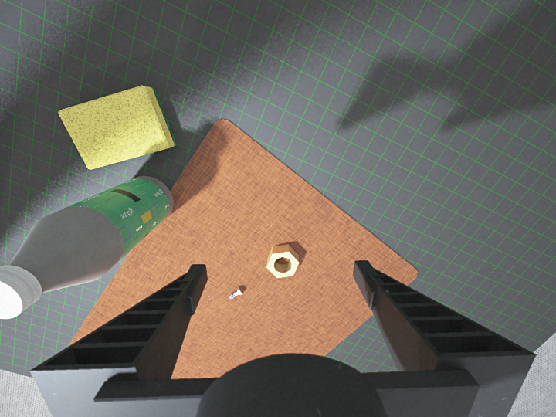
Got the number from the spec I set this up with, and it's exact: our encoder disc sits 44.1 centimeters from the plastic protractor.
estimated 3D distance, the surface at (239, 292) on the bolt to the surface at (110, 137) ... 25.2 centimeters
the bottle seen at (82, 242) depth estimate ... 18.2 centimeters
